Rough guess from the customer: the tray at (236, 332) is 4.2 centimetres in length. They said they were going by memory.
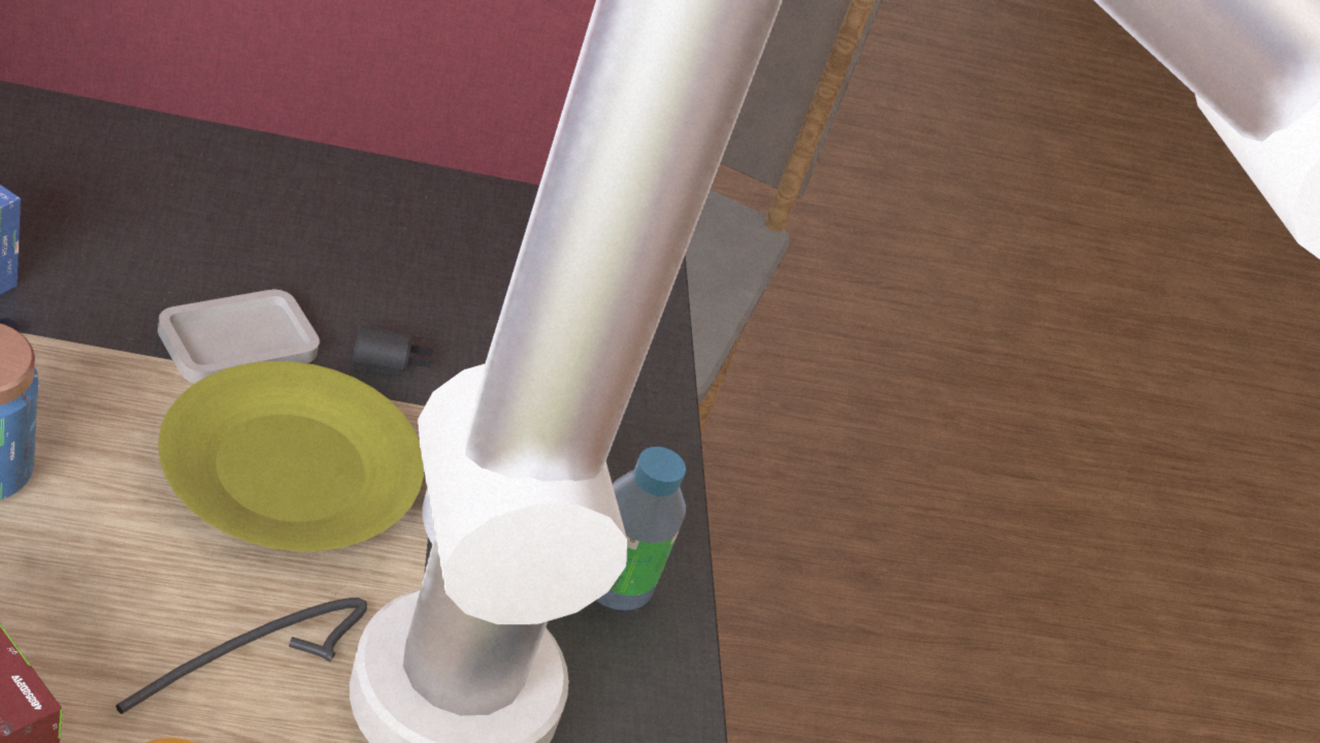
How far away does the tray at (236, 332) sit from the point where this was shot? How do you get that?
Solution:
Physical size ~ 10.1 cm
Edges: (166, 347), (308, 322)
Size in the image = sqrt((308 - 166)**2 + (347 - 322)**2) = 144 px
Focal length ~ 1760 px
Depth = focal length * physical size / size in the image = 1760 * 10.1 / 144 = 123.4 cm
